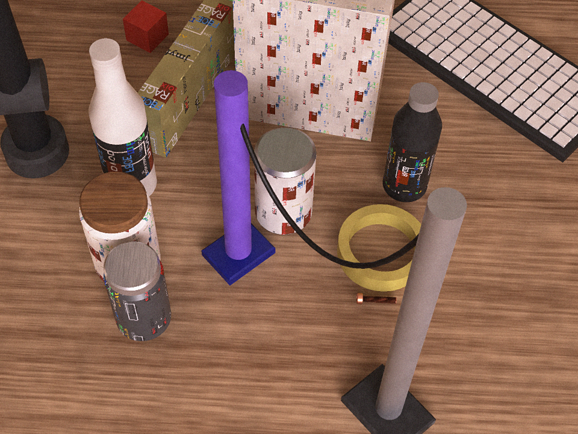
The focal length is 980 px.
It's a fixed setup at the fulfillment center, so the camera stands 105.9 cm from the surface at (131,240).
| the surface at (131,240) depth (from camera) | 105.9 cm |
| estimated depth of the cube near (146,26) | 131.6 cm |
